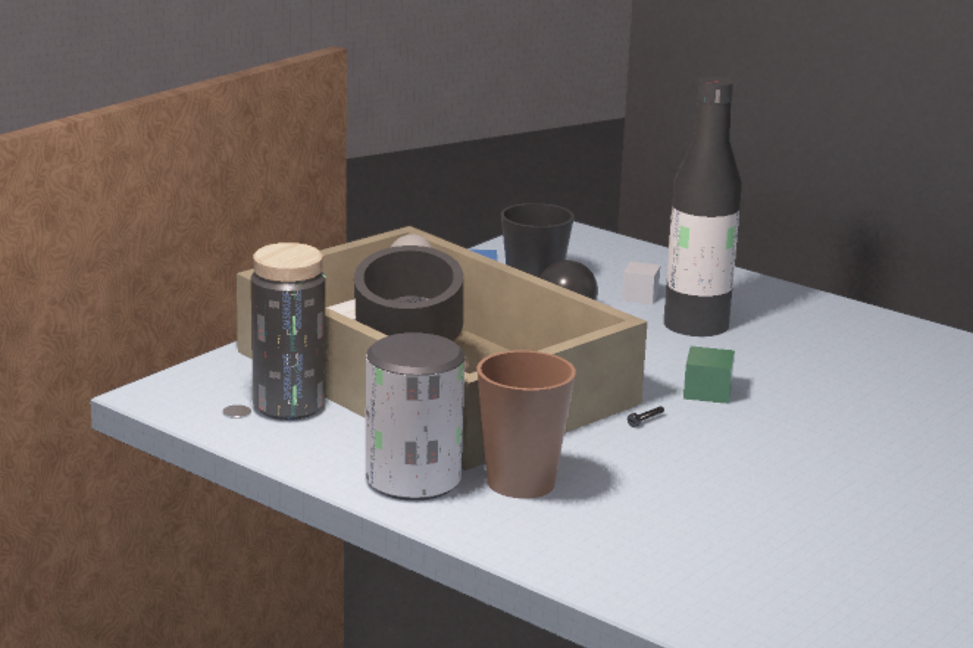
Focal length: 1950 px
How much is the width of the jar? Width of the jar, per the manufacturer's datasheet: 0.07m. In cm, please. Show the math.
Physical span: about 7.0 cm (given)
There's nothing to calculate: the width is 7.0 cm.
